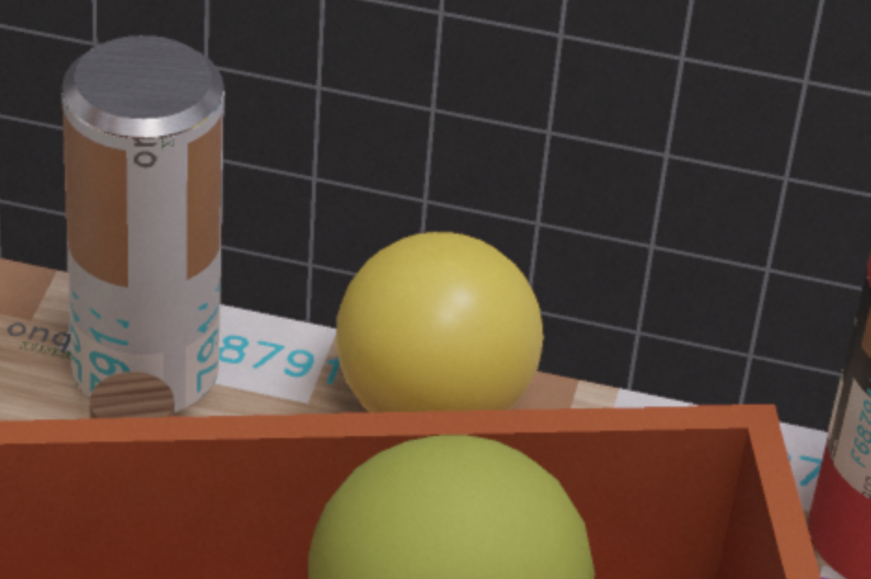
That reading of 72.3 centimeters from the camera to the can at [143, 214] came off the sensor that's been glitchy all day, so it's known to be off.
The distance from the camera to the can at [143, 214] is 91.7 centimeters.
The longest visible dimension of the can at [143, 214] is 11.8 centimeters.
